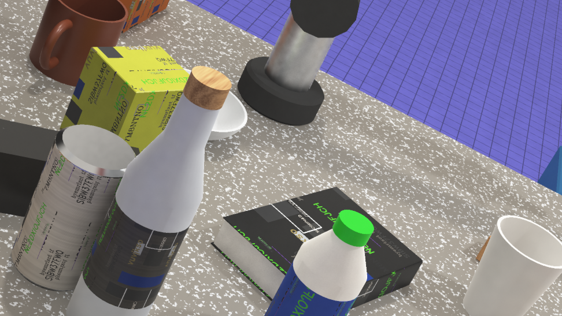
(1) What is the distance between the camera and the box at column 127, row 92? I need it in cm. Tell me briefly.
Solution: 106.6 cm from the camera.
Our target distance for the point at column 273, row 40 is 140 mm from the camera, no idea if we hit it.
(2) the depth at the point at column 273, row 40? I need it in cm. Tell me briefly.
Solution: Approximately 321.9 cm.
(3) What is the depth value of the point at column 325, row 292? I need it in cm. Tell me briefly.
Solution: Looks like 92.7 cm.
